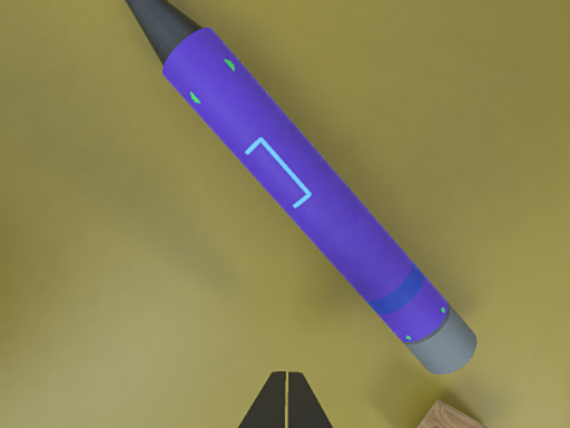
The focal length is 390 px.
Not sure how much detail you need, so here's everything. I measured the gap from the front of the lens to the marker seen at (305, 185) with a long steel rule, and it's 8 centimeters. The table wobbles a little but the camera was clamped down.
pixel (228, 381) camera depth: 10 centimeters
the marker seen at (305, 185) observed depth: 8 centimeters
